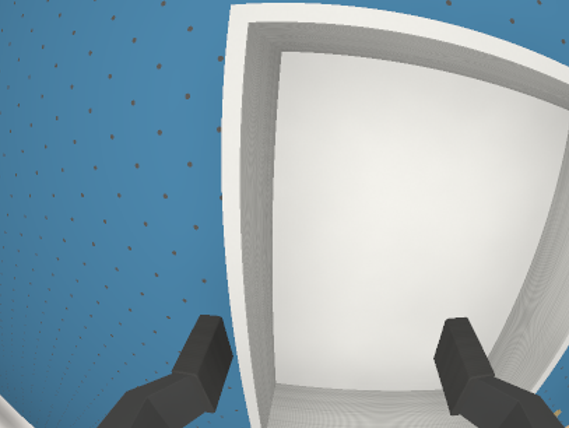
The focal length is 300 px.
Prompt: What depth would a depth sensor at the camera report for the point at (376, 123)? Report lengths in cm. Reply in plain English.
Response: The camera is 10 cm from the point at (376, 123).

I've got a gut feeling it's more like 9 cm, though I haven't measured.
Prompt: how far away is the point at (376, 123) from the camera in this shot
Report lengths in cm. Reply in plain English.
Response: About 10 cm.

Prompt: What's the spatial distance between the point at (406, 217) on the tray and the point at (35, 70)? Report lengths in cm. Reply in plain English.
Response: I'd say 20 cm.

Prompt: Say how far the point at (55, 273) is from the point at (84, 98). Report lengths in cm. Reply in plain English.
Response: The distance is about 12 cm.

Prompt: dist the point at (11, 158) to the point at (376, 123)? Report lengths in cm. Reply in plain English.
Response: Approximately 21 cm.

